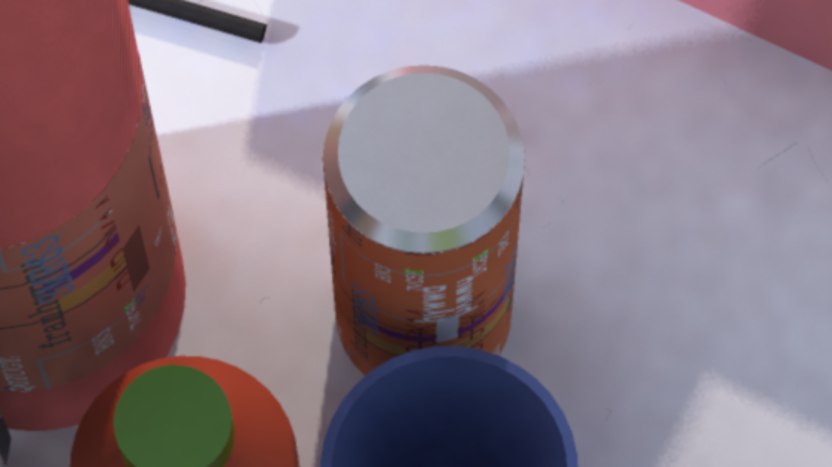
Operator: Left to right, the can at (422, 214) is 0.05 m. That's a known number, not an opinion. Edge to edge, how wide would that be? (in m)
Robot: The width of the can at (422, 214) is 0.05 m.
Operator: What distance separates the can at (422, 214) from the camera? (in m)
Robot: Along the camera's viewing axis, the can at (422, 214) is 0.76 m out.
